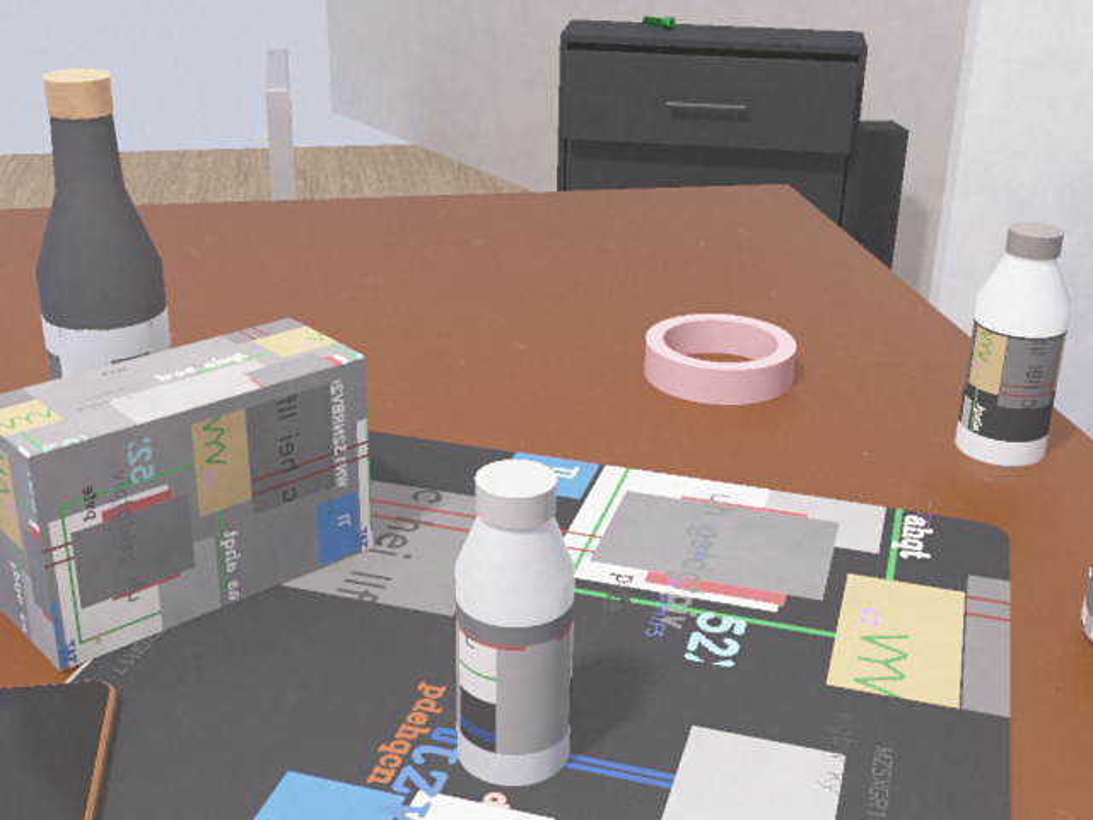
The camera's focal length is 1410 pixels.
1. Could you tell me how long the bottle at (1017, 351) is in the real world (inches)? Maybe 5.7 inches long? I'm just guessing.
~5.5 inches
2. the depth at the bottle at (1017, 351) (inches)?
~31.2 inches
